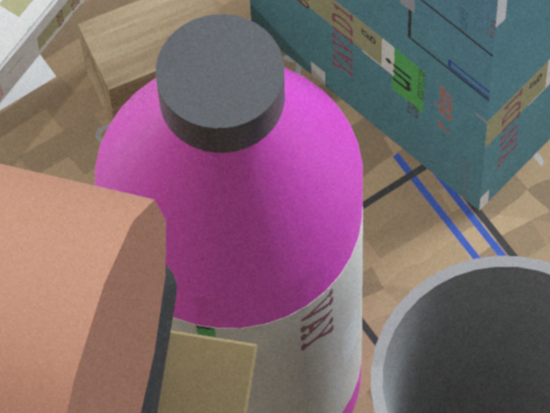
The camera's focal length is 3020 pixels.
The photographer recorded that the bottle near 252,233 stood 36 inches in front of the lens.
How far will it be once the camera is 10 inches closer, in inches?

26 inches.

